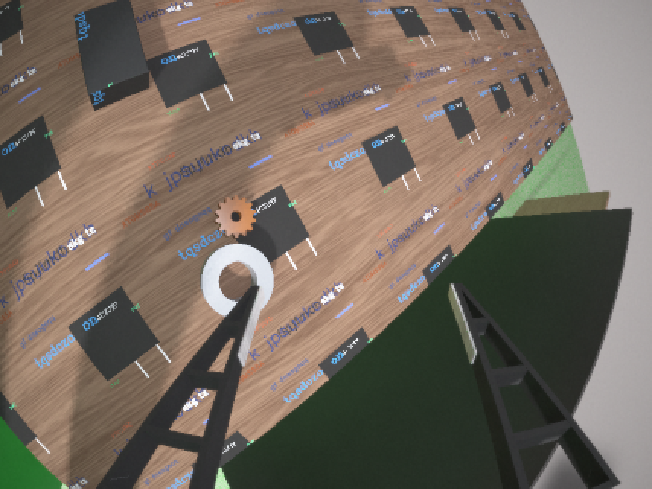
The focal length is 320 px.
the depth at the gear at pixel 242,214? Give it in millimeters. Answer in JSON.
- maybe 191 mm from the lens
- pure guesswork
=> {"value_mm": 258}
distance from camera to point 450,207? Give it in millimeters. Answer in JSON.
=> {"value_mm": 393}
